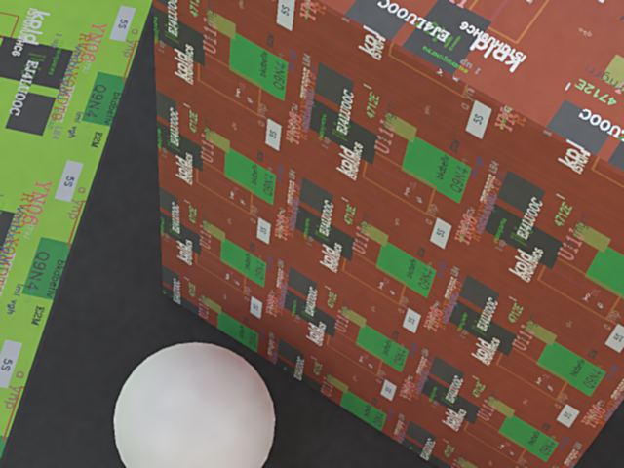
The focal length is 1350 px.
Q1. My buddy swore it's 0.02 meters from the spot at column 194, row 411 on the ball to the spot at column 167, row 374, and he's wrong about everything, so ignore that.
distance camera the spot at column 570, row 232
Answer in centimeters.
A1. 34.6 centimetres

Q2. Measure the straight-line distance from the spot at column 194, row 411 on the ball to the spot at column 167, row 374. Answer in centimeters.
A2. 1.7 centimetres

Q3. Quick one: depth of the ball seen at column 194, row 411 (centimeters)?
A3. 45.1 centimetres

